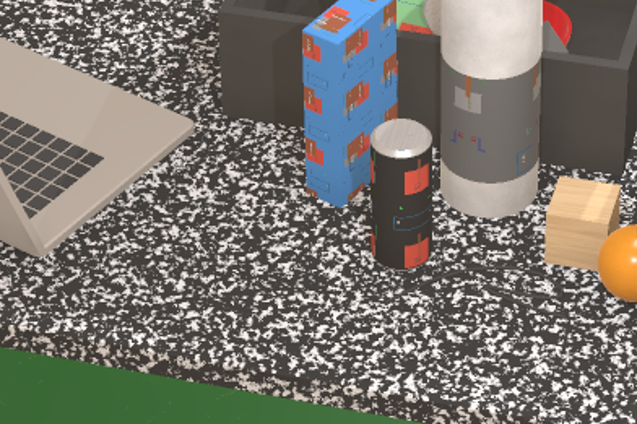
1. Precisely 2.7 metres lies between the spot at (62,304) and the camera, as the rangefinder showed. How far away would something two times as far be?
Going by the figure you gave, it's 5.4 metres.
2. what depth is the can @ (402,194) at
2.67 metres from the camera.
